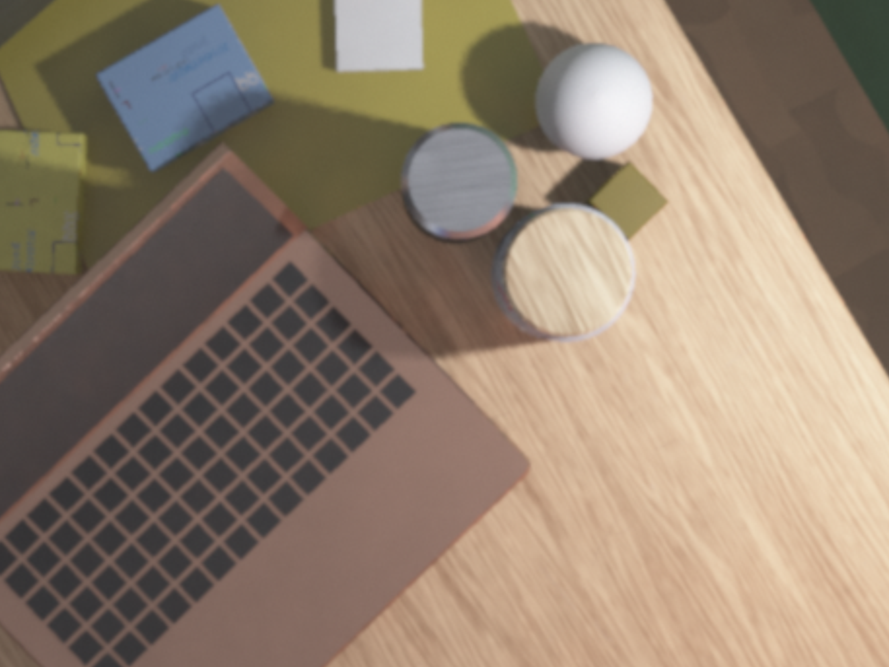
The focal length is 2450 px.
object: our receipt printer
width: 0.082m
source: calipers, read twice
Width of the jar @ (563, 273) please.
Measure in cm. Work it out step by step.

Distance ≈ 140.2 cm
Edges: (493, 273), (633, 273)
Apparent size = 633 - 493 = 140 px
Actual size = distance × apparent size / focal length = 140.2 × 140 / 2450 = 8.0 cm
